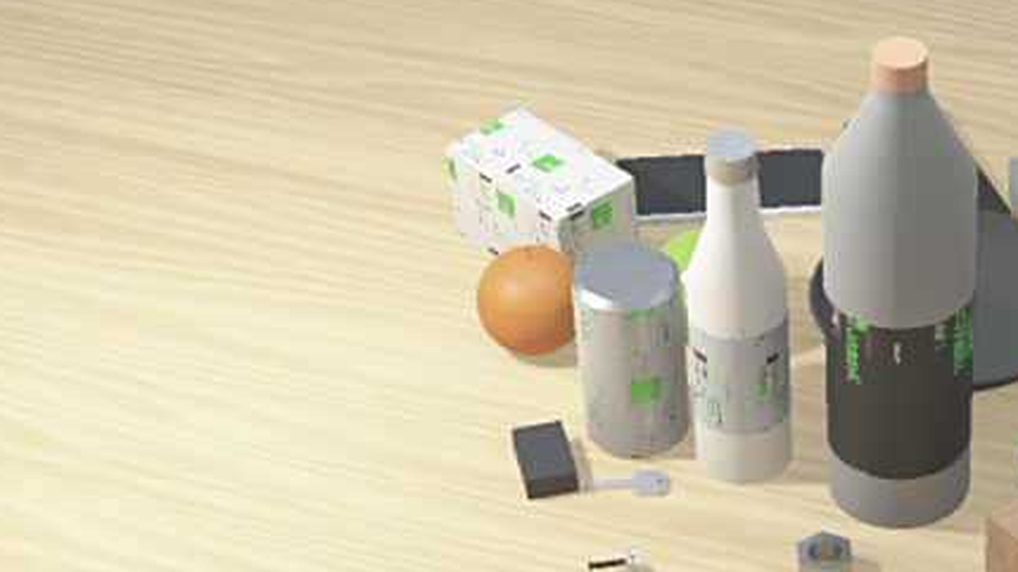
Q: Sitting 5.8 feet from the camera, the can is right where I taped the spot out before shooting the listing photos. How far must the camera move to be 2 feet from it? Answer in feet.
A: 3.8
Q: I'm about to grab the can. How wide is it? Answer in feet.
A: 0.2
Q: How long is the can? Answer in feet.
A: 0.4
